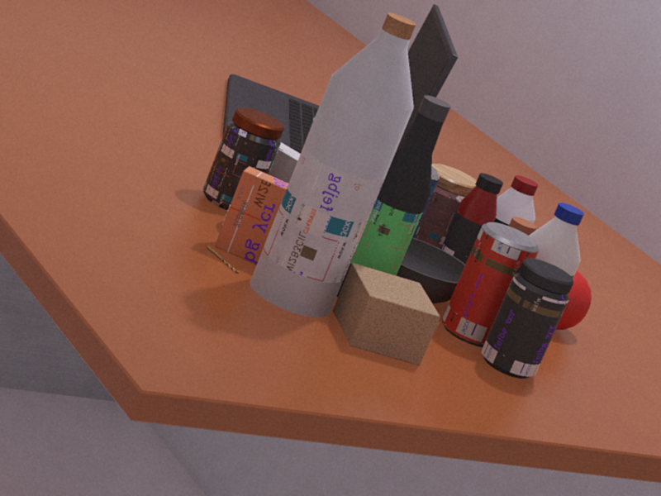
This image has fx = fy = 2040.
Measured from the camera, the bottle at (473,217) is 2.36m away.
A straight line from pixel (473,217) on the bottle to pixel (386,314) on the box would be 0.36m long.
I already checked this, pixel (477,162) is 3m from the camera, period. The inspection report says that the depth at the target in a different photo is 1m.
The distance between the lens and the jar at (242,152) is 2.28m.
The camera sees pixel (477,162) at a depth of 3m.
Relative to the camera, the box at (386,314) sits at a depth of 2.03m.
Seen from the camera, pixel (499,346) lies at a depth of 2.13m.
